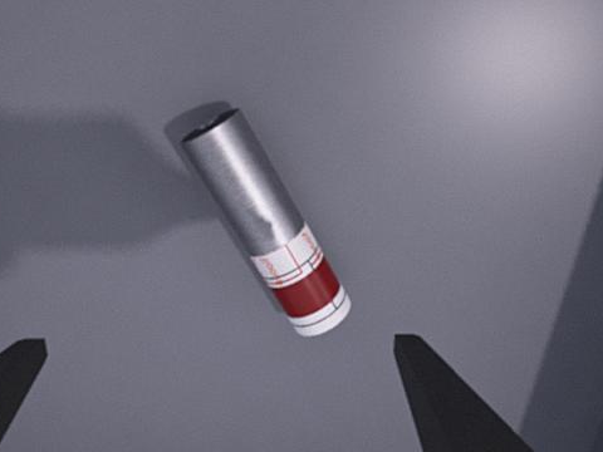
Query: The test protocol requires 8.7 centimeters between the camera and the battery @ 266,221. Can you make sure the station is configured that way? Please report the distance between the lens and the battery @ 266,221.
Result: approximately 14.6 centimeters
